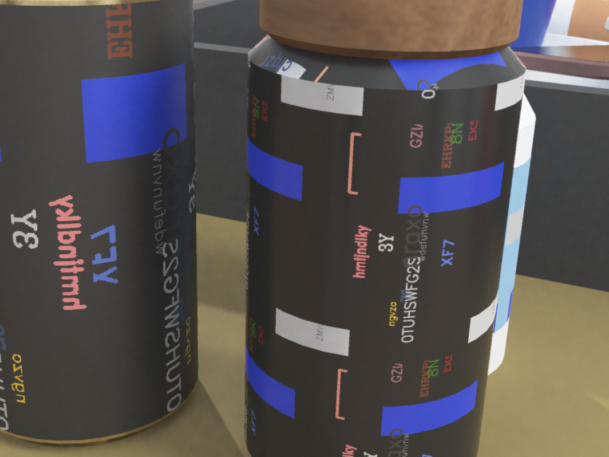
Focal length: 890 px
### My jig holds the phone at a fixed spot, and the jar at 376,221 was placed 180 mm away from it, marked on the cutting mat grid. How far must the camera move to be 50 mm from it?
130 mm

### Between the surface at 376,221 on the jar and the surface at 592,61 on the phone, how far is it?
About 260 mm

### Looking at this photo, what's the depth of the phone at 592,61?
About 401 mm

